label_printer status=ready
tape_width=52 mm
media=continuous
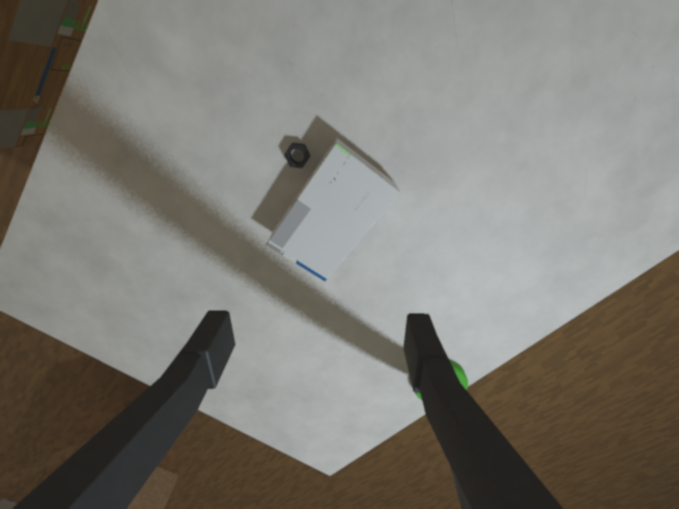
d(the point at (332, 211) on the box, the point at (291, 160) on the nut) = 76 mm.
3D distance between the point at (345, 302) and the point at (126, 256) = 316 mm.
